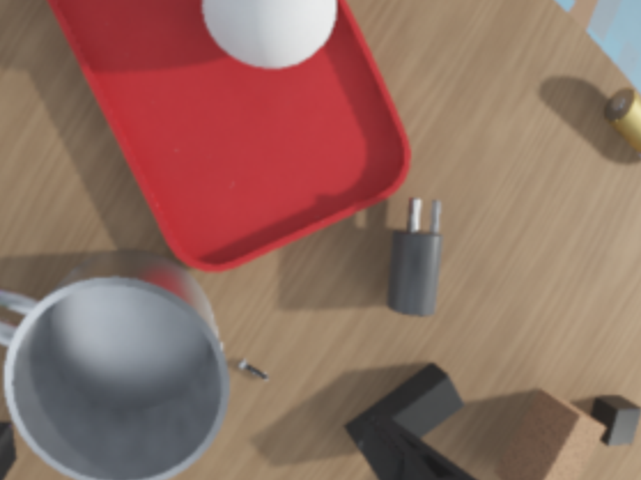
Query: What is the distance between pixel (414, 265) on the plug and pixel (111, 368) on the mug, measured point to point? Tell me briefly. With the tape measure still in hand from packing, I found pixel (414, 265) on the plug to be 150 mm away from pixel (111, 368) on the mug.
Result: 150 mm
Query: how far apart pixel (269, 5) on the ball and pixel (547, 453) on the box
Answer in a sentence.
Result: It comes to 261 mm.
